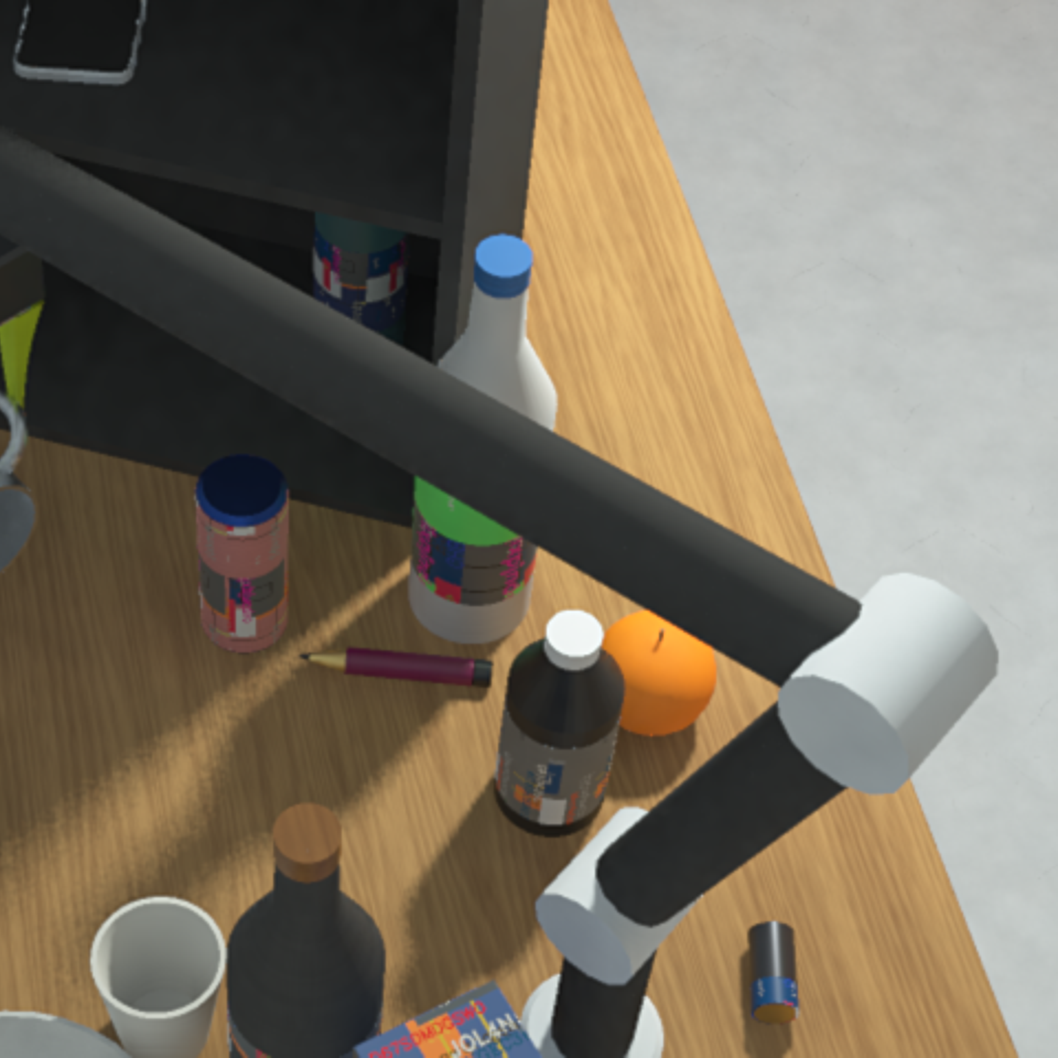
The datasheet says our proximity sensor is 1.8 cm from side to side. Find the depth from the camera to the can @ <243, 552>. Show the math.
Real size ≈ 5.1 cm
Opposite edges: (199, 553), (287, 553)
Size in pixels = 287 − 199 = 88 px
Focal length ≈ 2440 px
Depth = focal length × real size / size in pixels = 2440 × 5.1 / 88 = 141.4 cm
